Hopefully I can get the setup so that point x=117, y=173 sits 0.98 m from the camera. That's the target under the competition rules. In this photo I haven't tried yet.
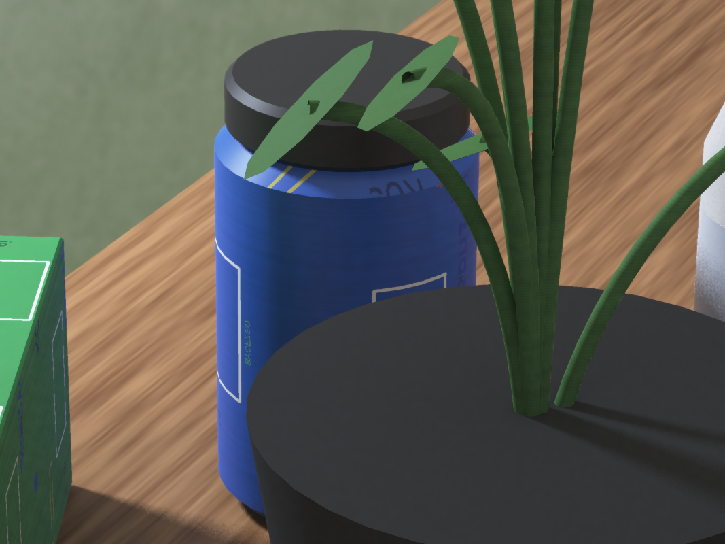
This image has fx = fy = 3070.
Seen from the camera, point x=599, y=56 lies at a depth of 1.109 m.
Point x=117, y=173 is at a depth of 1.429 m.
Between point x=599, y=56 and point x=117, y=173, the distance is 0.378 m.
